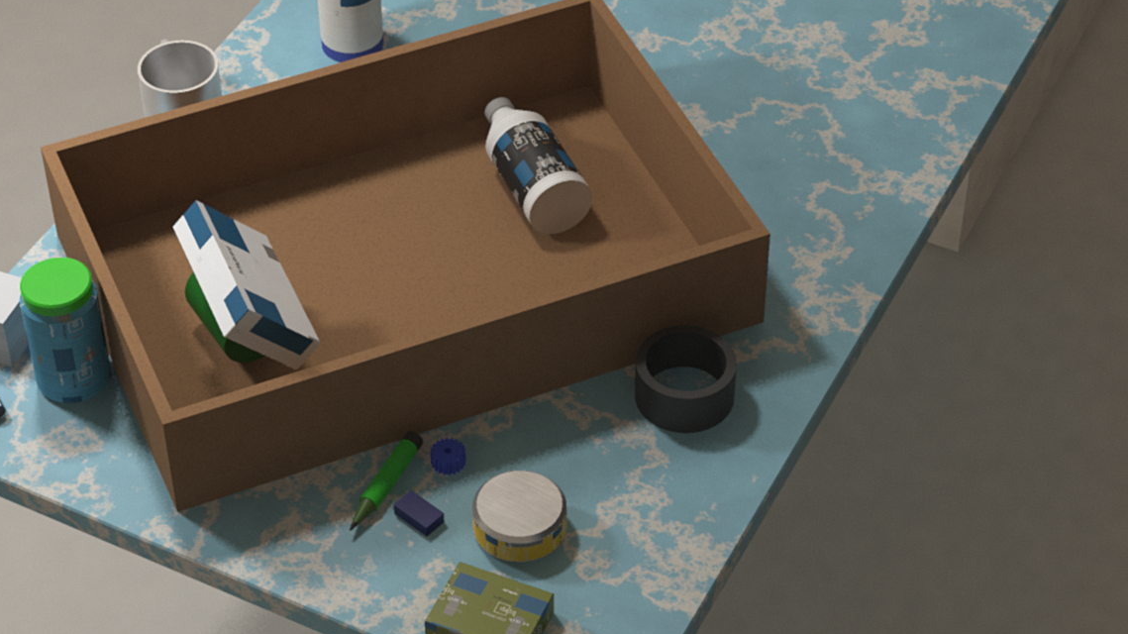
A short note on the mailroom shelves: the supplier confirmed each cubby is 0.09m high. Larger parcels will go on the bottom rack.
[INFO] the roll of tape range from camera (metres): 2.5
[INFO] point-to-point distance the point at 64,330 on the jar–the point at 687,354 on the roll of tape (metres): 0.59
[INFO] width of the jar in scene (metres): 0.07
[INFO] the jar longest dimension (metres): 0.14
